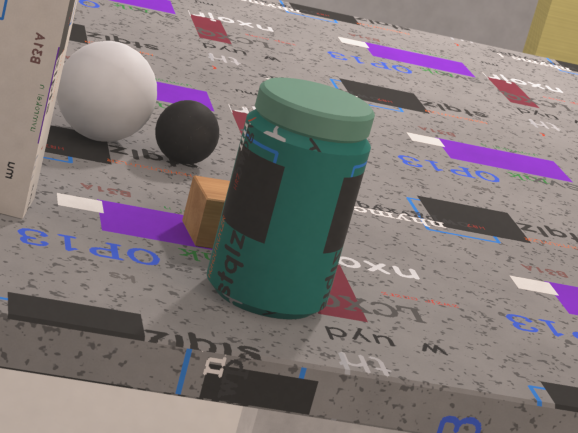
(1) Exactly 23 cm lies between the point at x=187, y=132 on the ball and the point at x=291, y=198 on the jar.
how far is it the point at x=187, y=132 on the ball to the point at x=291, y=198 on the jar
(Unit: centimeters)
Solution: 23cm.
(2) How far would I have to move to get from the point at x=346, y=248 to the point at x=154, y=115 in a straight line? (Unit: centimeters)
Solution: 23.2cm.
